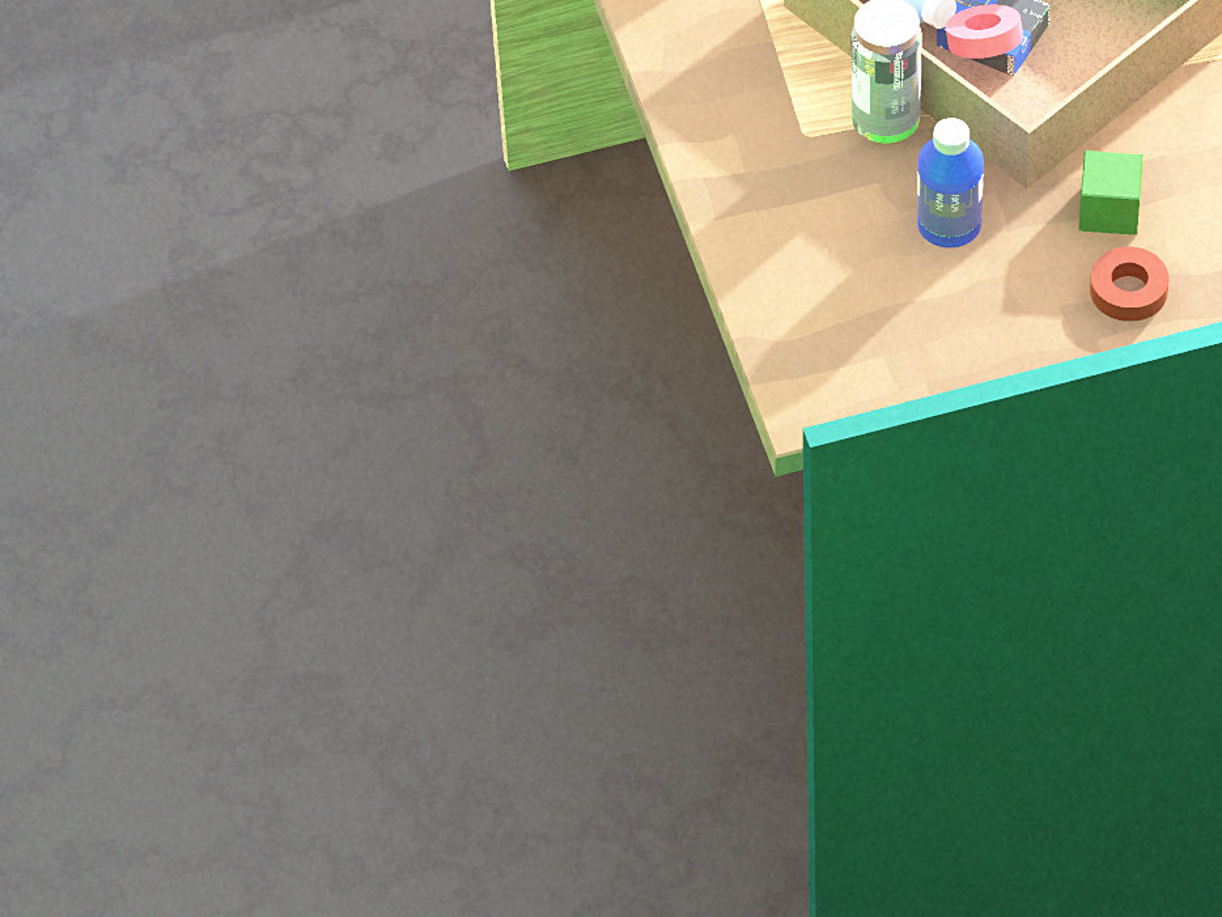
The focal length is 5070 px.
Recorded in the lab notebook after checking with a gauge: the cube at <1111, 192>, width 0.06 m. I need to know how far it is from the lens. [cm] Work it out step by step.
Actual span ≈ 6.0 cm (from the question)
Edge pixels: (1081, 190), (1139, 194)
Apparent span = √((1139 − 1081)² + (194 − 190)²) = 58 px
Depth = focal length × actual span / apparent span = 5070 × 6.0 / 58 = 524.5 cm
